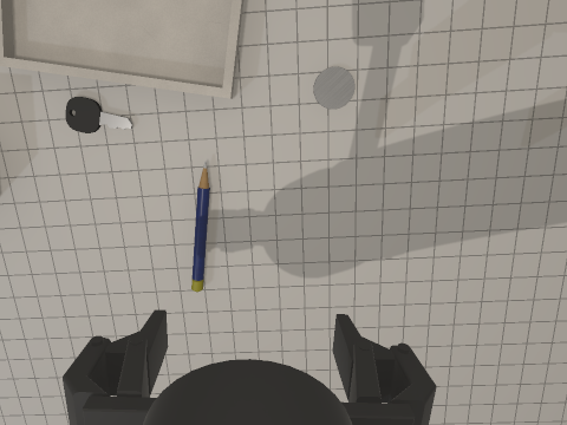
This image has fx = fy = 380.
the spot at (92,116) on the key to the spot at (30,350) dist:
7.3 inches
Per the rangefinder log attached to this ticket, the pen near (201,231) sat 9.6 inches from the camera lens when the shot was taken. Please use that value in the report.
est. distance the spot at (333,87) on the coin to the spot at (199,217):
4.5 inches
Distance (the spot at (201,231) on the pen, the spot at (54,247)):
4.1 inches
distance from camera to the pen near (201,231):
9.6 inches
